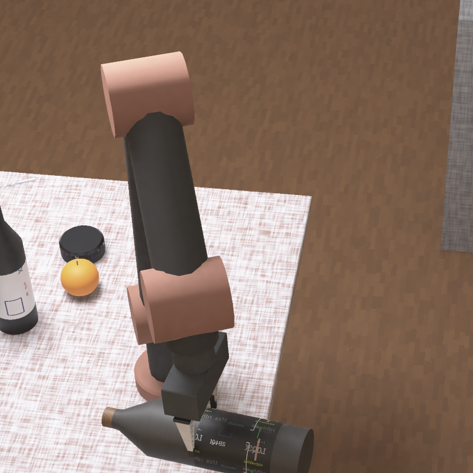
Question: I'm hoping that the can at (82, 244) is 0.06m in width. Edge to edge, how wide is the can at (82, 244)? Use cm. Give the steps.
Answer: Distance ~ 257.9 cm
Opposite edges: (59, 244), (104, 244)
Apparent size = 104 - 59 = 45 px
Focal length ~ 1360 px
Actual size = distance * apparent size / focal length = 257.9 * 45 / 1360 = 8.5 cm
